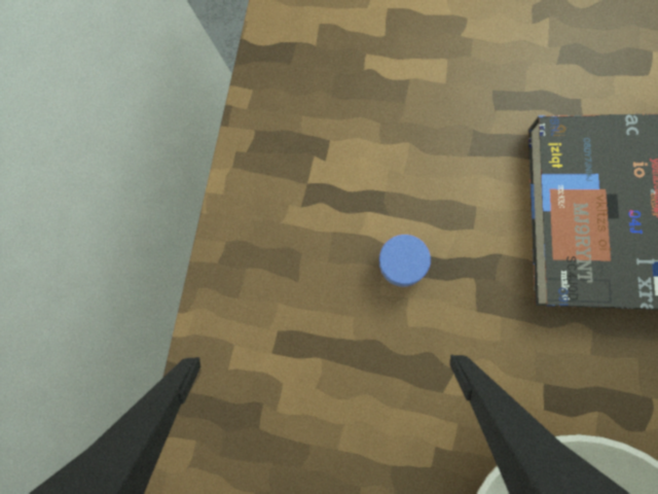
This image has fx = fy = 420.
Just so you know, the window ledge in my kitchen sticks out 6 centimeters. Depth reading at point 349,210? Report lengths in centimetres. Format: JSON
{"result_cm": 29.6}
